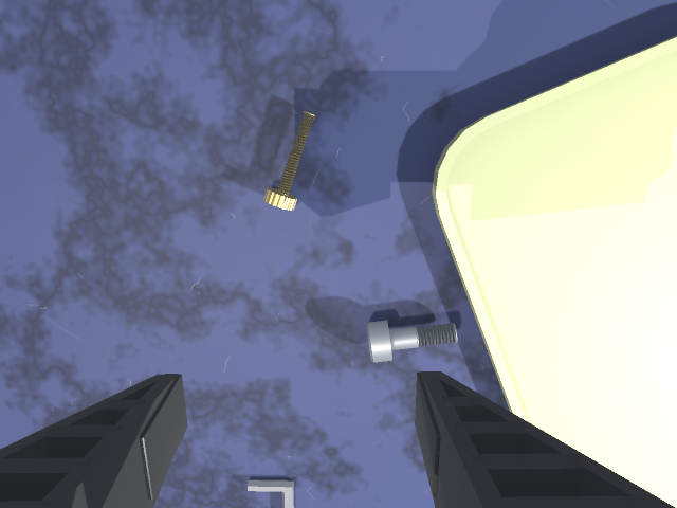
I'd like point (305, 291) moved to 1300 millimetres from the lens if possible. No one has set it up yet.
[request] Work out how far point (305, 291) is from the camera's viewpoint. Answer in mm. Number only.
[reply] 229
